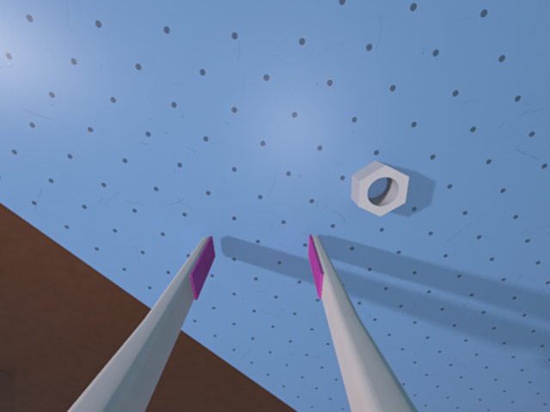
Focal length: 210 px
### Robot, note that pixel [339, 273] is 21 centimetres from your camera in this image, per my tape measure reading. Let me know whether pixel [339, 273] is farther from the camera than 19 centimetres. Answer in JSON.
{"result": true}

